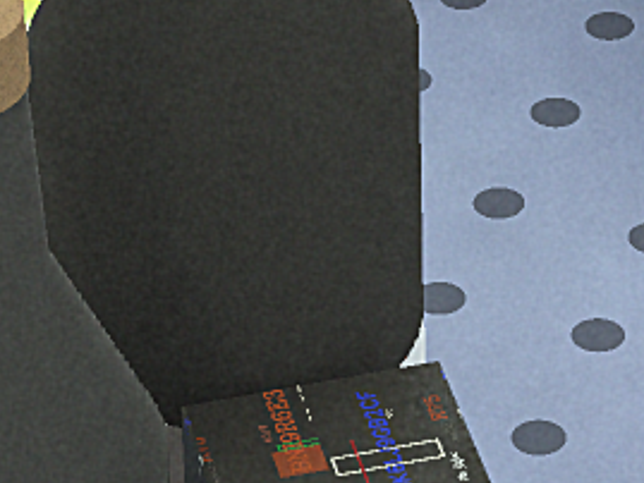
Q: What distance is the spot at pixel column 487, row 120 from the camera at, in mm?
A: 1395
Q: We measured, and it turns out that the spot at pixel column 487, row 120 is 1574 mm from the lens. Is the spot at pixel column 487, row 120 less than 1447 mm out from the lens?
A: Nope.
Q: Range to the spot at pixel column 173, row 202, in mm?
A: 1133
